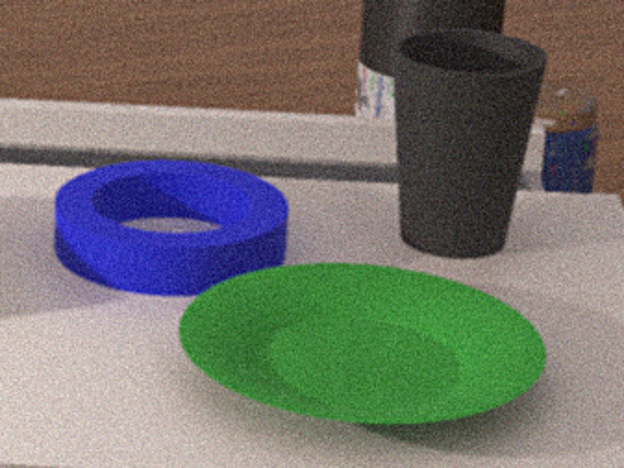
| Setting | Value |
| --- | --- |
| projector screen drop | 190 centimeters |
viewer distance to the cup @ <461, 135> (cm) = 87
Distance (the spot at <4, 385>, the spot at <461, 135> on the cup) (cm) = 25
